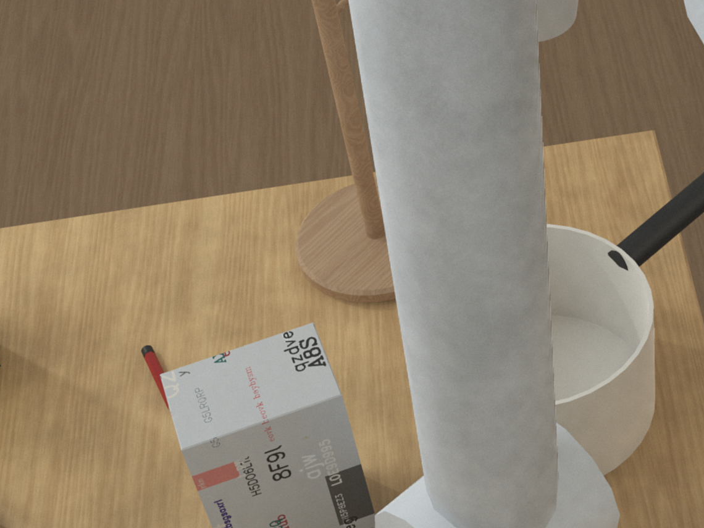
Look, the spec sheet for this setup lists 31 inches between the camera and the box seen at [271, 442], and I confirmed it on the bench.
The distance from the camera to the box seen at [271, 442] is 31 inches.
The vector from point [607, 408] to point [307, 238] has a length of 11 inches.
